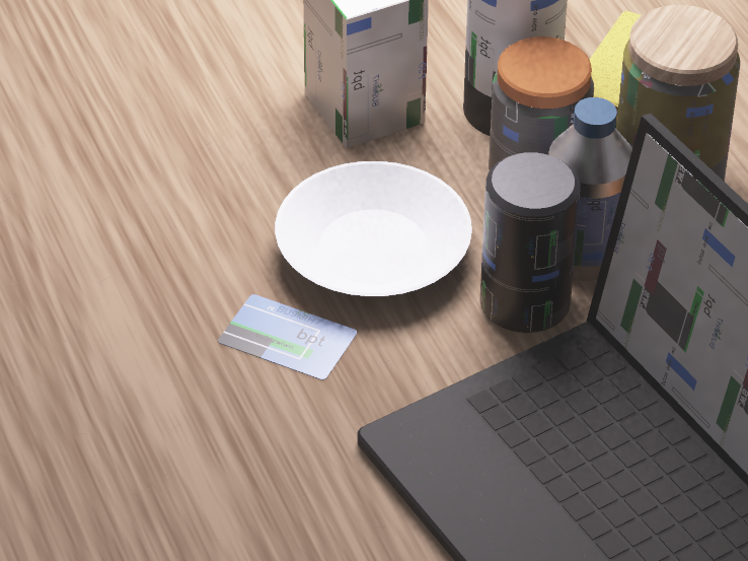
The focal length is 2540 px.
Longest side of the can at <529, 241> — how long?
0.4 ft
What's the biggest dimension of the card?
0.3 ft
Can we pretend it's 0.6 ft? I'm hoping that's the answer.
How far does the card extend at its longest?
0.3 ft
